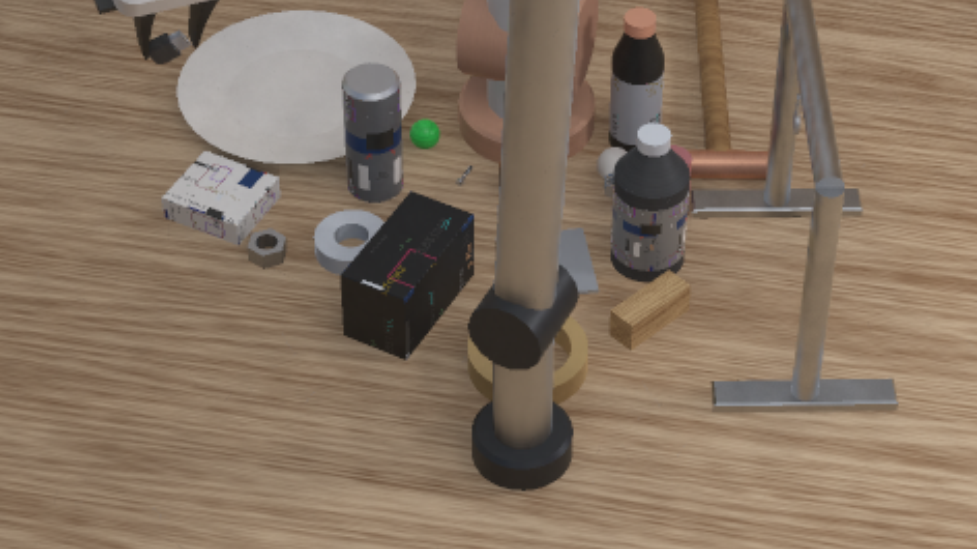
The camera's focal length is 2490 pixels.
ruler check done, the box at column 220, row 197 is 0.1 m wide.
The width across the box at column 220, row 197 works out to 0.1 m.
